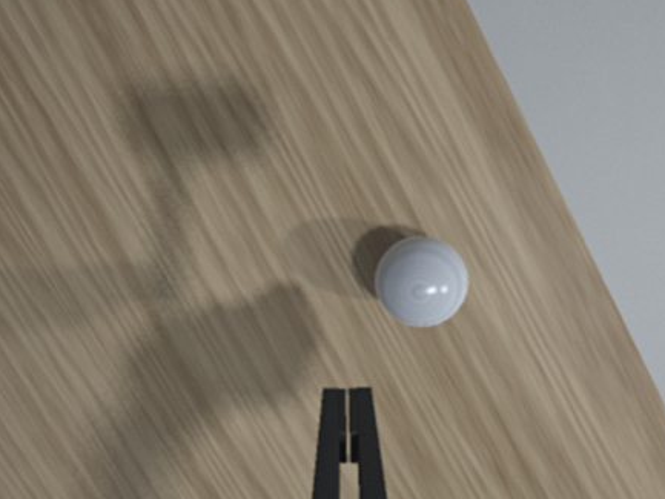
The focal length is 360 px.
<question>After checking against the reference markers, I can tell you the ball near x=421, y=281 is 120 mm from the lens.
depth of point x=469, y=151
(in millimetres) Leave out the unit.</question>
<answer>143</answer>
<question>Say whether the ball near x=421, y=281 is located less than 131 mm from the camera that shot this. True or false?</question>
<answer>true</answer>
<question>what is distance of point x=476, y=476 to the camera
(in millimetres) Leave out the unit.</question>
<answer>159</answer>
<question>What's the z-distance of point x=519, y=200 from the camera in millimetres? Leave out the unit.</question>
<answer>141</answer>
